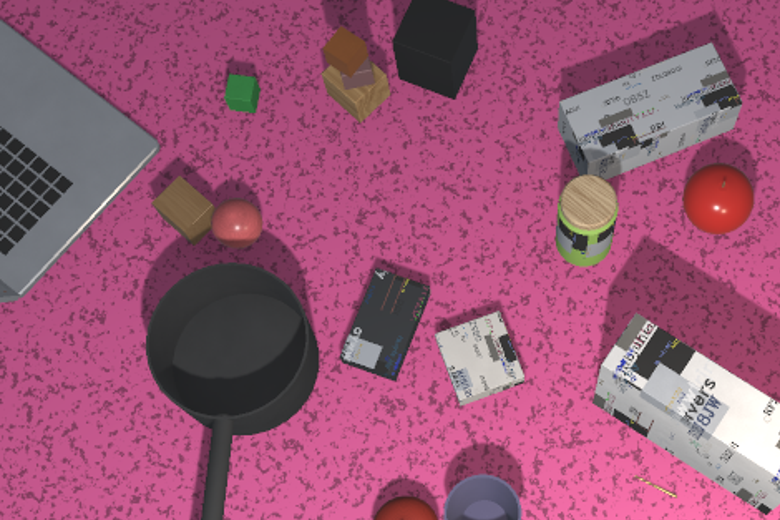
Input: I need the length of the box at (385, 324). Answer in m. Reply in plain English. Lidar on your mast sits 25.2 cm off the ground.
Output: It's 0.11m long.
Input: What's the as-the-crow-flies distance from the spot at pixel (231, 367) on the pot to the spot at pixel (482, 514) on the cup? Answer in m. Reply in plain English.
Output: They're about 0.32m apart.
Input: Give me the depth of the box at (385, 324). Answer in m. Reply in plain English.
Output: 1.48m or so.
